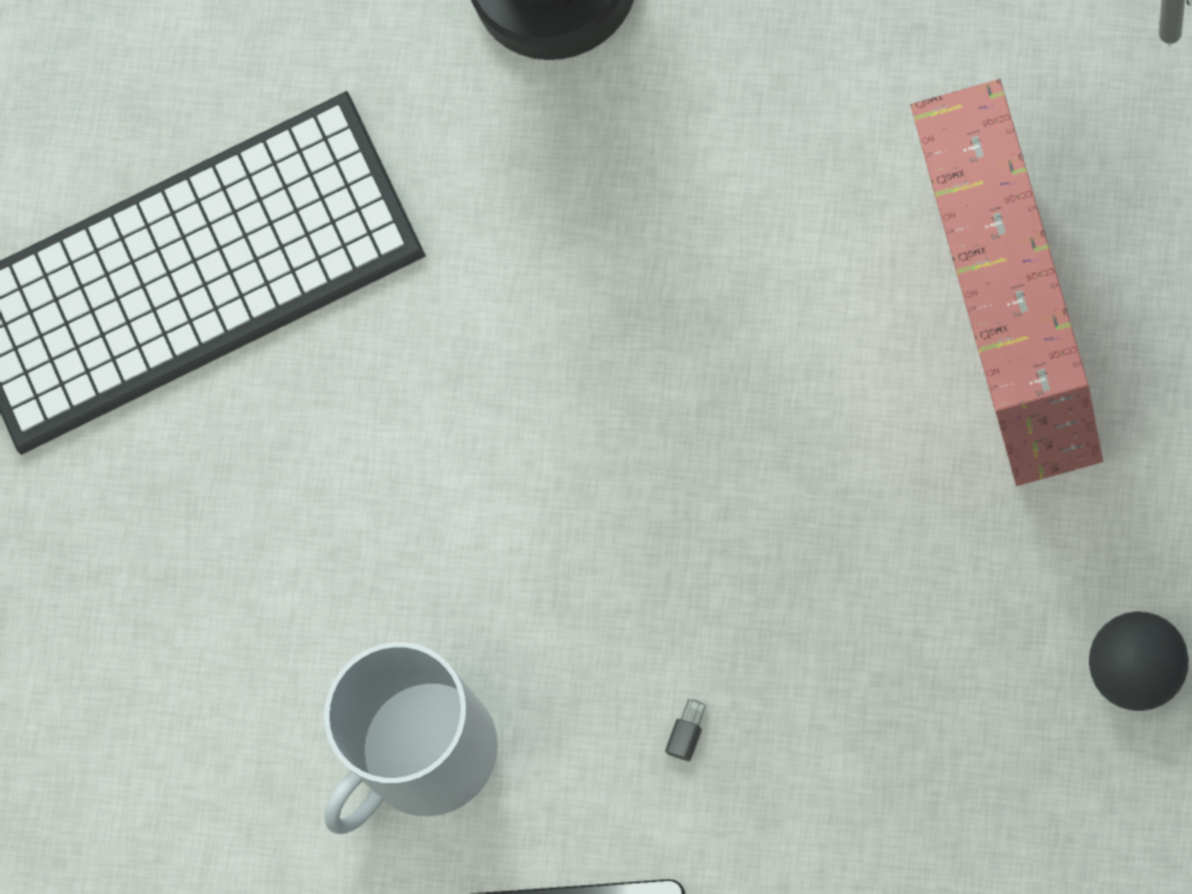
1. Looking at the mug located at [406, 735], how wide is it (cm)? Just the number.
11
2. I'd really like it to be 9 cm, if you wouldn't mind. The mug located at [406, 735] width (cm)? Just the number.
11
